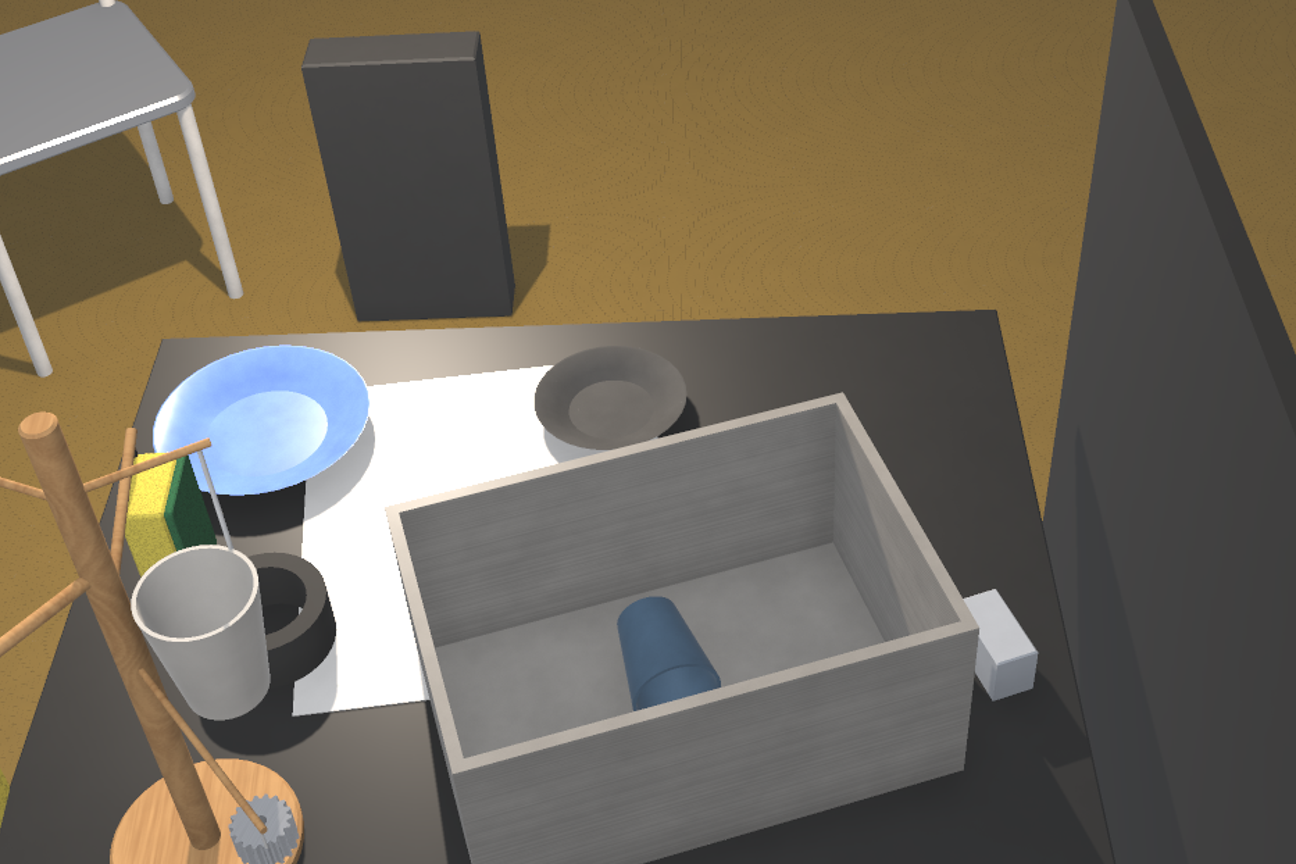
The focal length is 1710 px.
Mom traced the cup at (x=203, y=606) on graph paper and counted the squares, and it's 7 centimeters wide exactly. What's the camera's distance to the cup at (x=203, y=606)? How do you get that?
Actual size ≈ 7.0 cm (given)
Edge pixels: (163, 662), (260, 600)
Size in pixels = sqrt((260 - 163)^2 + (662 - 600)^2) = 115 px
Depth = focal length * actual size / size in pixels = 1710 * 7.0 / 115 = 104.1 cm
